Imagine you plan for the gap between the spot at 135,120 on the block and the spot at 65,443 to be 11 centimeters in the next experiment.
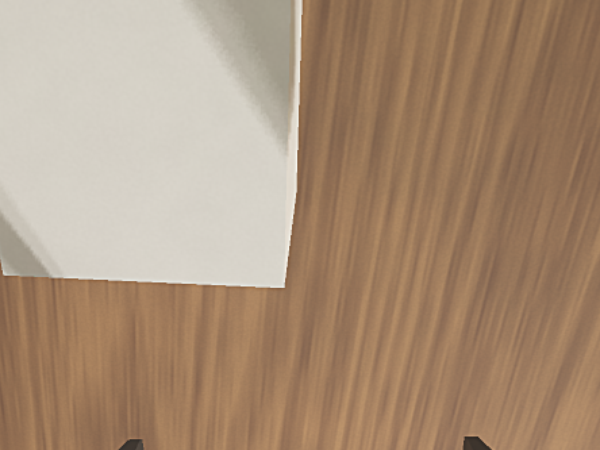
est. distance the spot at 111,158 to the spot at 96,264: 2 centimeters.
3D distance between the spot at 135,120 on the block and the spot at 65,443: 14 centimeters.
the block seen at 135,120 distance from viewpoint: 10 centimeters.
